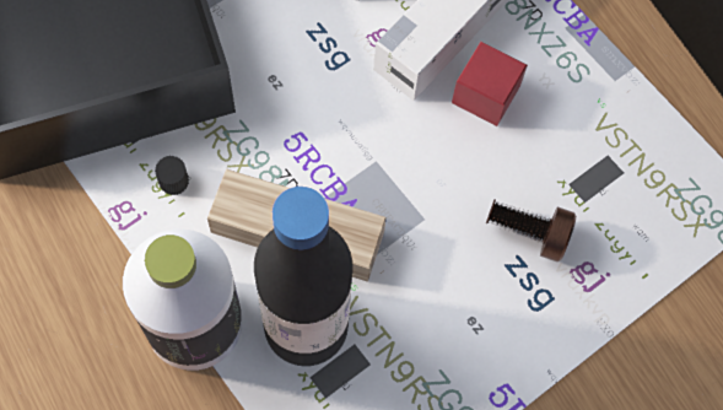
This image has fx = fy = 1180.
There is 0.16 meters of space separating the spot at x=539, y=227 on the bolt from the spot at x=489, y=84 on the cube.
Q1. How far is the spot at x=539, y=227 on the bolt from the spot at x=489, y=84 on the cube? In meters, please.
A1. 0.16 meters

